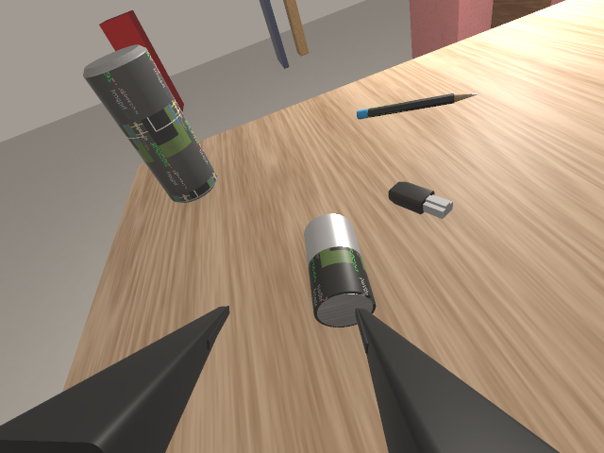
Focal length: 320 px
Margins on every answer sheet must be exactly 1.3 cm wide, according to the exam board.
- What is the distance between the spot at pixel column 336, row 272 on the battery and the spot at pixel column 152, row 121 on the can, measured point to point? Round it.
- approximately 20 cm
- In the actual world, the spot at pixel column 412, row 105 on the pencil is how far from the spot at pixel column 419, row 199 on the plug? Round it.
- approximately 15 cm
